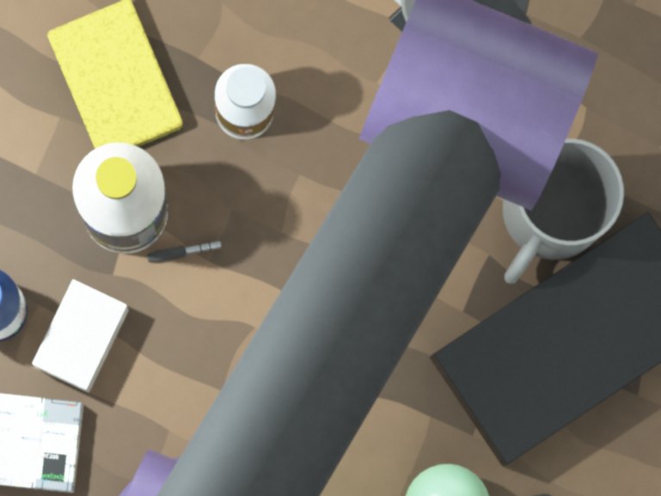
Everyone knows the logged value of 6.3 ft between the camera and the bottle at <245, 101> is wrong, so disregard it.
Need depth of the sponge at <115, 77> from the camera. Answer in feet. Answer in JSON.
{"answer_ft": 7.4}

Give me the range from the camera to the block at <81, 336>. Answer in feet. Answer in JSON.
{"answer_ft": 7.2}

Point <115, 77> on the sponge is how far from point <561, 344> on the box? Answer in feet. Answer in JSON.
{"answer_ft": 1.3}

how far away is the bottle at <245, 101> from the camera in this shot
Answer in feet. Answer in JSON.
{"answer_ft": 7.1}

